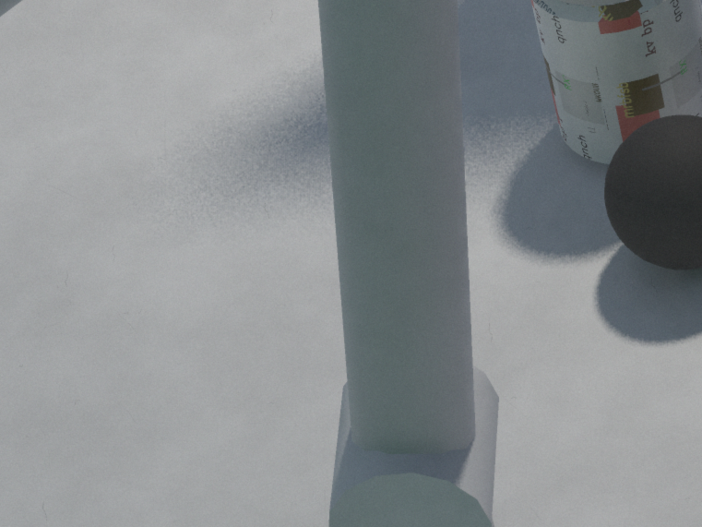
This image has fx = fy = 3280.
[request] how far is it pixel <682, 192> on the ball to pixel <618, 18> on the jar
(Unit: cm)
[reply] 9 cm
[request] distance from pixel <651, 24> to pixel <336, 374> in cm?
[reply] 20.5 cm
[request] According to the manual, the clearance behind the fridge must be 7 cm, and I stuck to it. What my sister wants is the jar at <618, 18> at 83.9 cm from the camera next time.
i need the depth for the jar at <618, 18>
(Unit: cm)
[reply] 142.4 cm
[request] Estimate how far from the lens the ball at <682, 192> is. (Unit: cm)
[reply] 138.2 cm
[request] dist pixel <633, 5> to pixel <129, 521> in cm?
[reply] 31.1 cm
